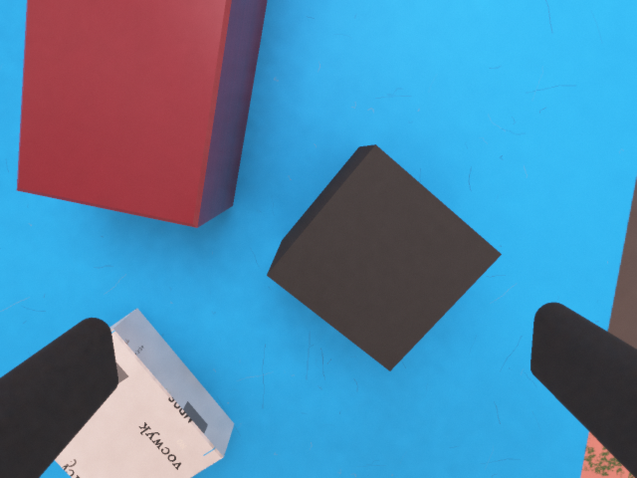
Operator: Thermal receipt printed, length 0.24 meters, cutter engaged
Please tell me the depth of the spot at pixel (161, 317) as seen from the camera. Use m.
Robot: About 0.2 meters
